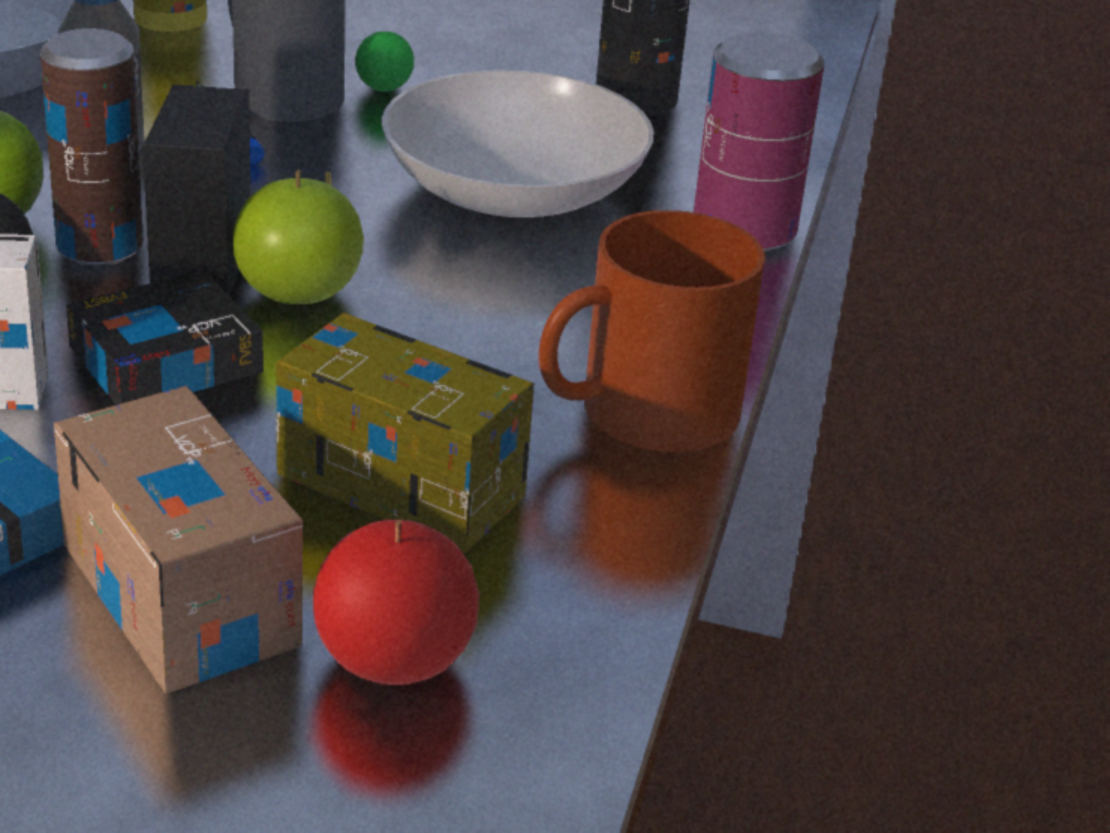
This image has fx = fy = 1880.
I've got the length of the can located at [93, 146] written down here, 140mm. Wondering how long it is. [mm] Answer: The true length of the can located at [93, 146], not its pixel size, is 140mm.
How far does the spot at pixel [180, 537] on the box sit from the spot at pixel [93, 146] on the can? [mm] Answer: Going straight from the spot at pixel [93, 146] on the can to the spot at pixel [180, 537] on the box covers 361mm.
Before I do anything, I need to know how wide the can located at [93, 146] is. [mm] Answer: The physical width of the can located at [93, 146] comes out to 52mm.
